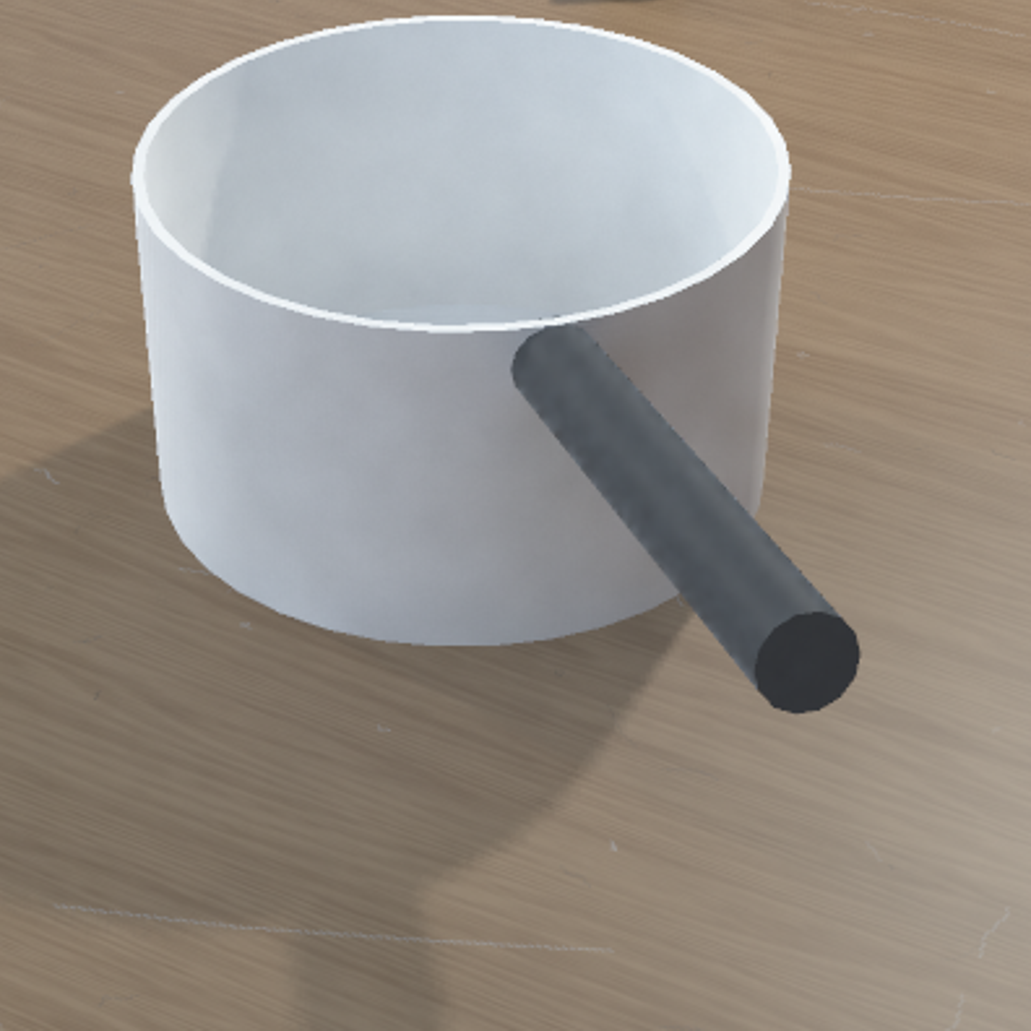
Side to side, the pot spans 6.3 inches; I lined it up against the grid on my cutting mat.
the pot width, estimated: 6.3 inches.
